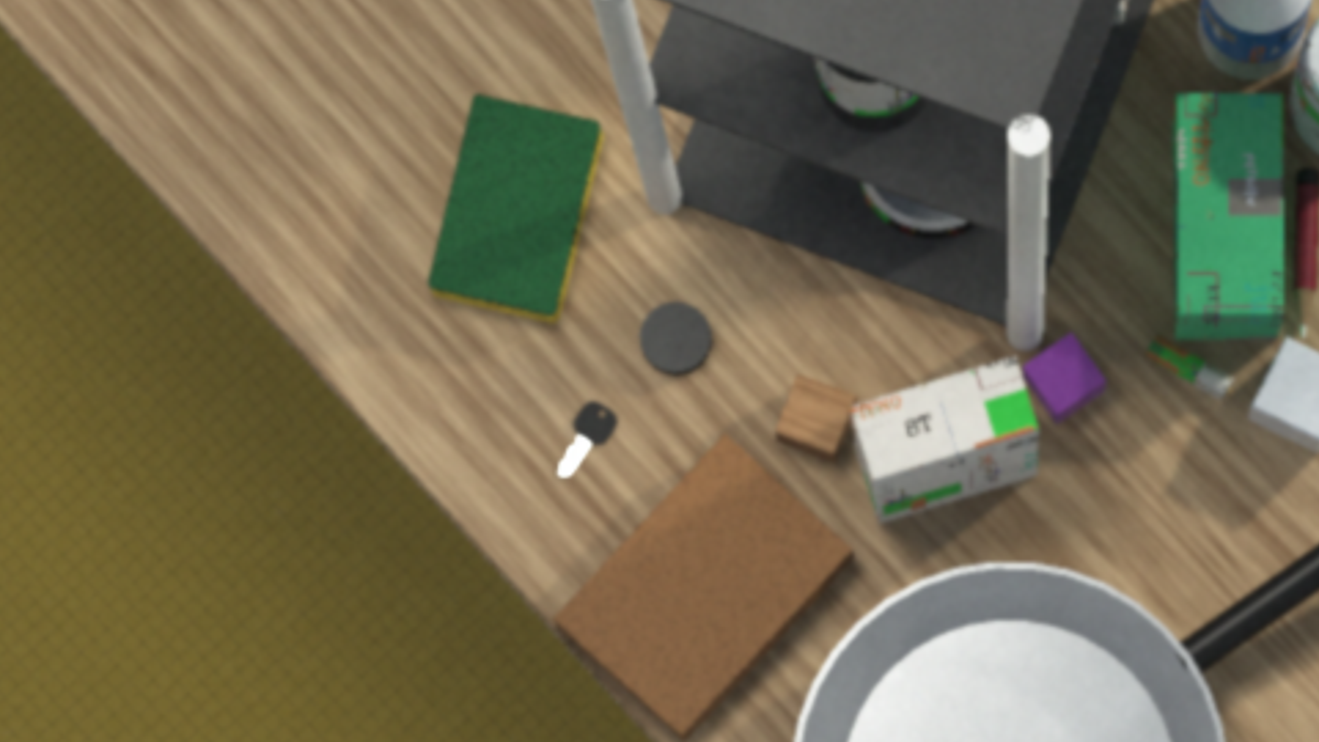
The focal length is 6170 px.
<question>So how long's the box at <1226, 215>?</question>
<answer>about 0.13 m</answer>
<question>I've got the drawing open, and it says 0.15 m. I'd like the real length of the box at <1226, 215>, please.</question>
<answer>0.15 m</answer>
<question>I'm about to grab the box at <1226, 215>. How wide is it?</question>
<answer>about 0.07 m</answer>
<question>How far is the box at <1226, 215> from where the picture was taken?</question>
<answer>about 3.82 m</answer>
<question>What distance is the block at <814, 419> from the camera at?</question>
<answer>about 3.85 m</answer>
